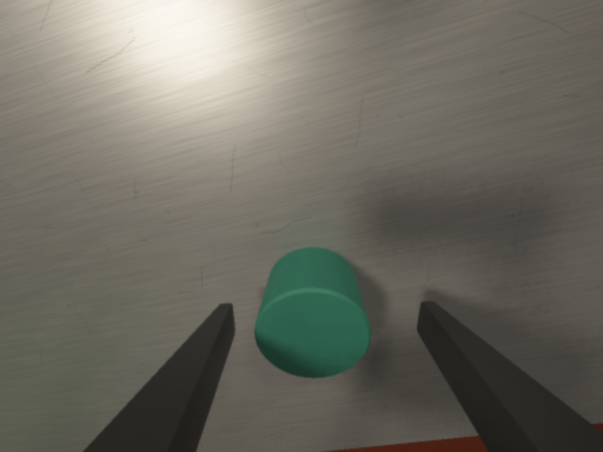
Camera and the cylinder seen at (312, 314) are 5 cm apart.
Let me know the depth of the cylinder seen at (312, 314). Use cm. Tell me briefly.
It's 5 cm away.
